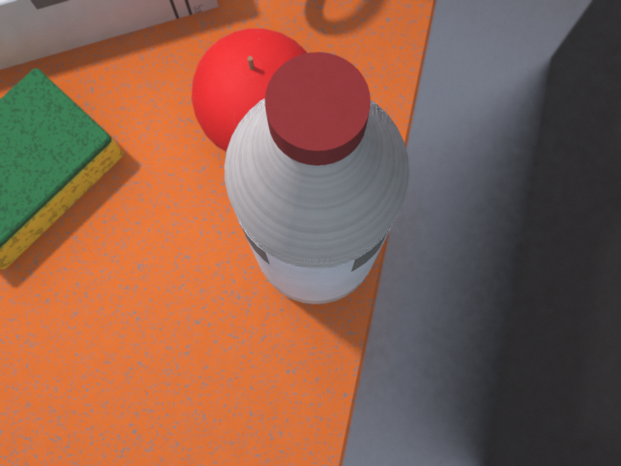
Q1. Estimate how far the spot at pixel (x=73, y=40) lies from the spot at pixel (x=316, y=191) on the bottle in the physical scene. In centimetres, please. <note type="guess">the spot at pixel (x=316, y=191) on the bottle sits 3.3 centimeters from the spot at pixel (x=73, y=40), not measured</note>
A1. 25.9 centimeters

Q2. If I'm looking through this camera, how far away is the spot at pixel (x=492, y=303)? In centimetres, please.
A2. 129.4 centimeters

